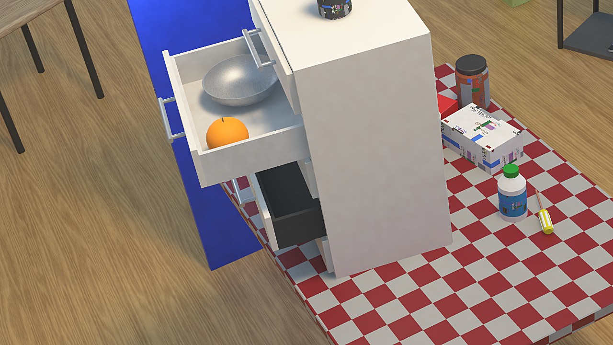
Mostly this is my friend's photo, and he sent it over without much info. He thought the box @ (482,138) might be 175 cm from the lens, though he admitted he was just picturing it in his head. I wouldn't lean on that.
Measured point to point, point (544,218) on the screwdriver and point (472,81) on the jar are 41 cm apart.
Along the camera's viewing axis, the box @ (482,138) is 222 cm out.
